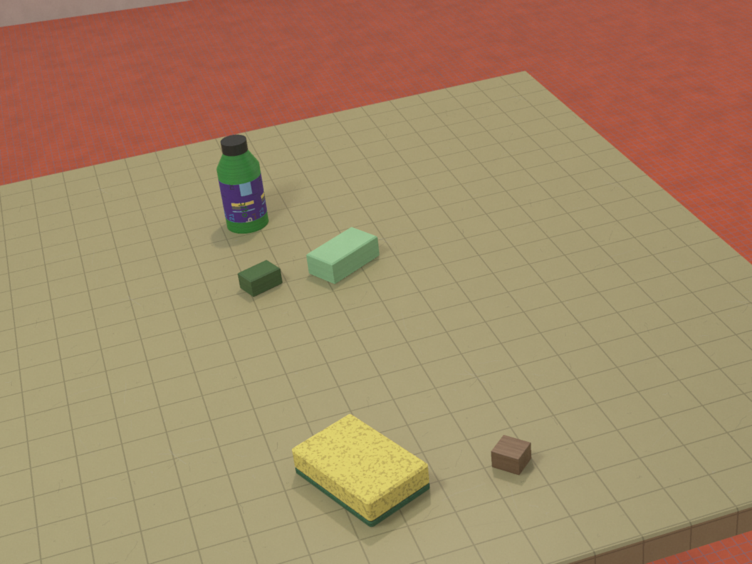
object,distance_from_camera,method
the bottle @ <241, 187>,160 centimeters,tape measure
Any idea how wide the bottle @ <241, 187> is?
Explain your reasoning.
Depth ≈ 160.0 cm (from the question)
Edges: (219, 187), (262, 180)
Apparent span = sqrt((262 - 219)^2 + (187 - 180)^2) = 44 px
Focal length ≈ 1250 px
Real span = depth * apparent span / focal length = 160.0 * 44 / 1250 = 5.6 cm
